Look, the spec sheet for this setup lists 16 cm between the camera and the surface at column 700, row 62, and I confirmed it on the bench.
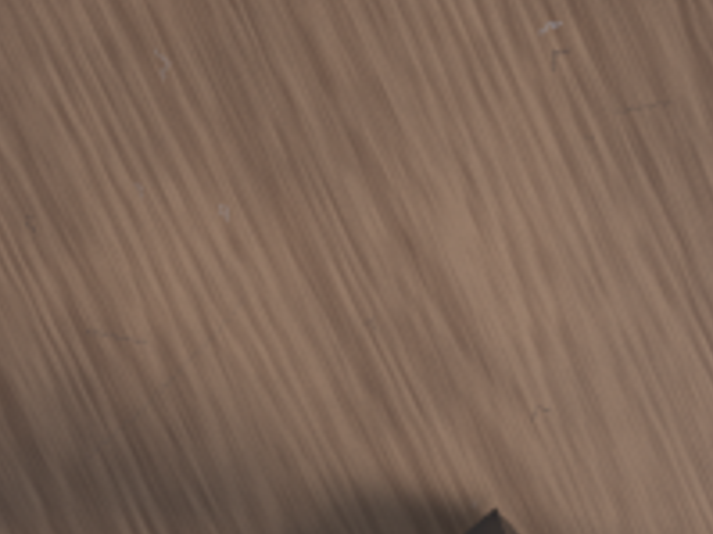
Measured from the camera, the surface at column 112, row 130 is 17 cm away.
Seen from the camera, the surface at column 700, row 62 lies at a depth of 16 cm.
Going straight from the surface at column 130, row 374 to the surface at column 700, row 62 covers 11 cm.
